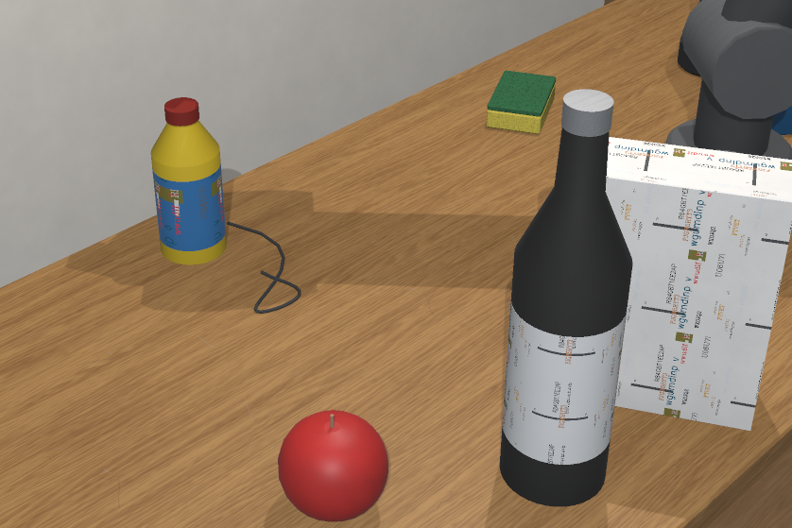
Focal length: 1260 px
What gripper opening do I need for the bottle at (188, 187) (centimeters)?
6 cm
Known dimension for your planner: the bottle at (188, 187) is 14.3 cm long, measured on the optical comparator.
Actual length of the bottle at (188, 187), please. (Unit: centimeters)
14.3 cm
